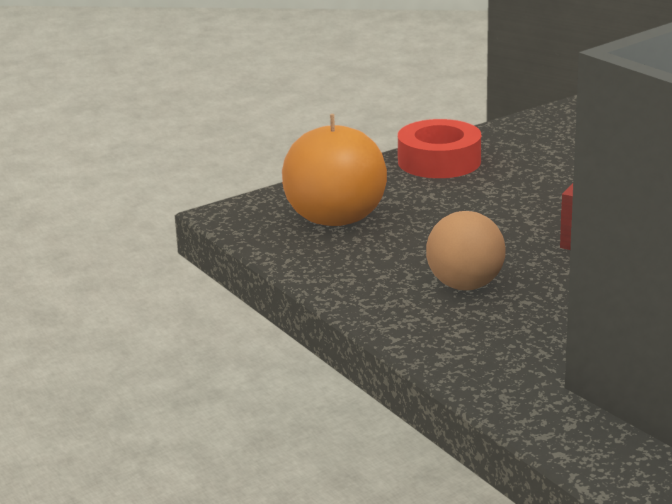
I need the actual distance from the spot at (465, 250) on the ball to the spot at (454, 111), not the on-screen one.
Looks like 103.8 inches.
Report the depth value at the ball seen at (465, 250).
That's 31.3 inches.
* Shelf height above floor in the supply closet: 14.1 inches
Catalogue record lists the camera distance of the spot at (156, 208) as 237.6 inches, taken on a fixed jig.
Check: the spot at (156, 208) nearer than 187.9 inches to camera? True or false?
False.
